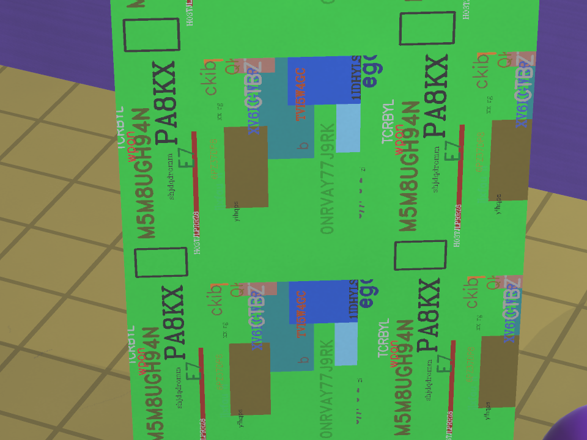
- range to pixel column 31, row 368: 69.6 centimeters.
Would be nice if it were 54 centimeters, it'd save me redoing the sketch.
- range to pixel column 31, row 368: 69.6 centimeters.
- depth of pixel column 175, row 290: 55.5 centimeters.
